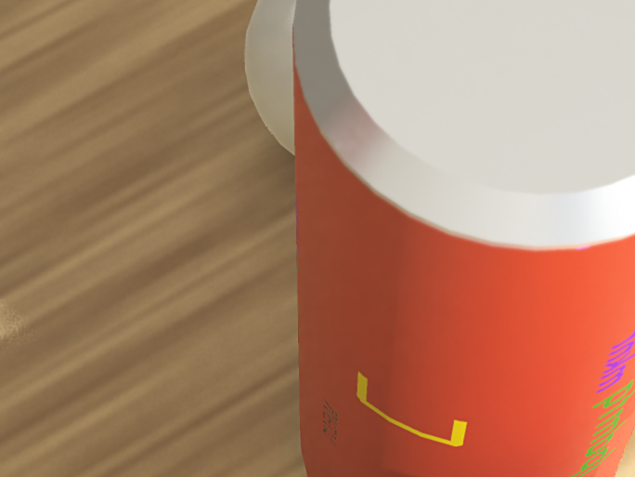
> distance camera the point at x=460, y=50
About 213 mm.
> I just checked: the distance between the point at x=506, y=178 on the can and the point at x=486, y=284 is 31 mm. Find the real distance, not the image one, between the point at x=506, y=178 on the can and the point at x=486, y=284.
31 mm.
